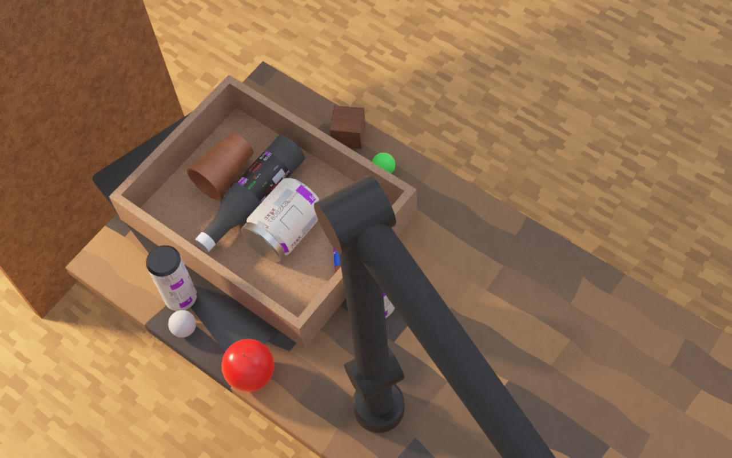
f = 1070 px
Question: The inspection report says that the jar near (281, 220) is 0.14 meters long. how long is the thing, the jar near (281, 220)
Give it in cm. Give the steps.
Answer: True size = 14.0 cm, as given
No estimate is needed, so the answer is 14.0 cm.
